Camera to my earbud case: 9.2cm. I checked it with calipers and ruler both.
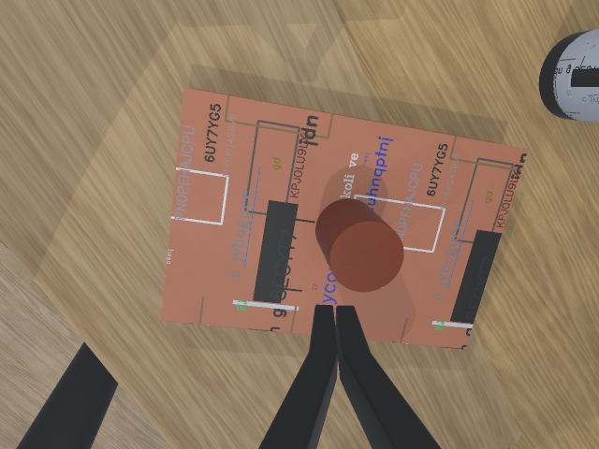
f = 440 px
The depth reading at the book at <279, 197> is 26.9cm.
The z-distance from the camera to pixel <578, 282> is 35.4cm.
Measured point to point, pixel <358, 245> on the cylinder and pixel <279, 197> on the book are 6.4cm apart.
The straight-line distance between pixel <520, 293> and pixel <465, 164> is 13.9cm.
